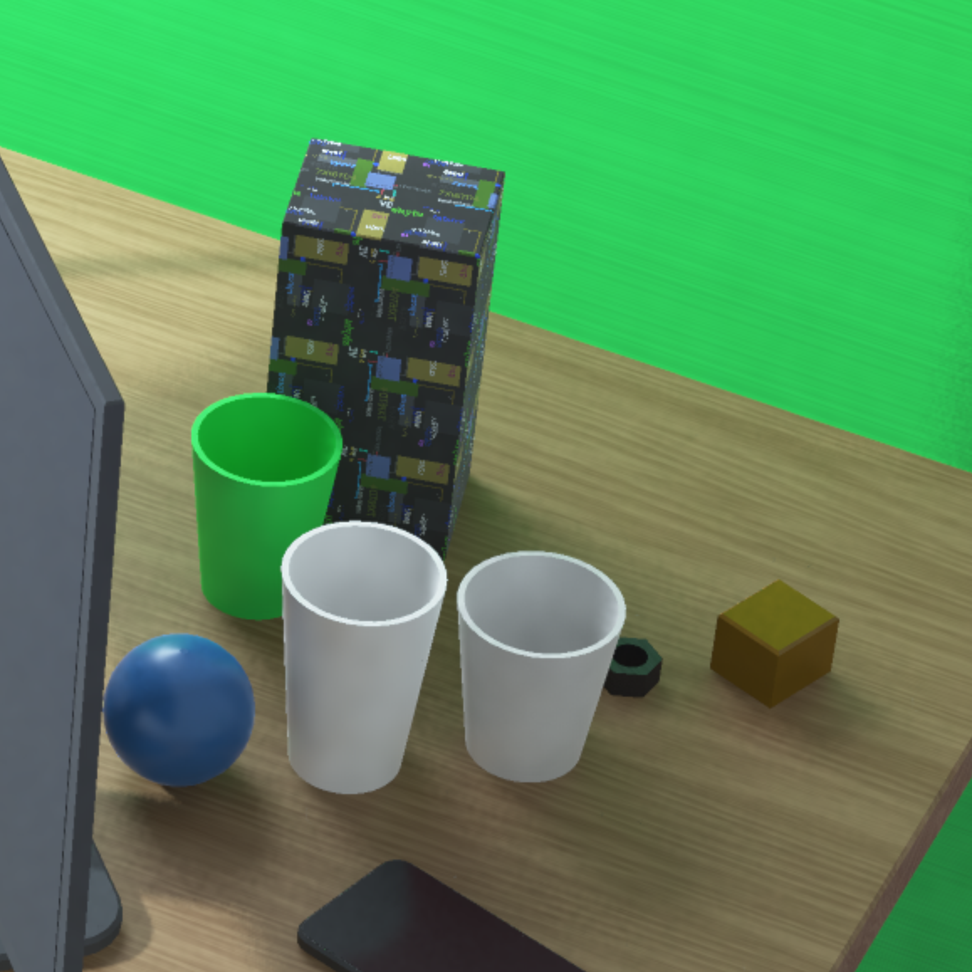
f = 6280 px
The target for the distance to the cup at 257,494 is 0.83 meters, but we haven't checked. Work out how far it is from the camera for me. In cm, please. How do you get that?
Actual span ≈ 5.8 cm
Opposite edges: (197, 506), (326, 506)
Span in the image = 326 − 197 = 129 px
Distance from the camera = focal length × actual span ÷ span in the image = 6280 × 5.8 ÷ 129 = 282.4 cm
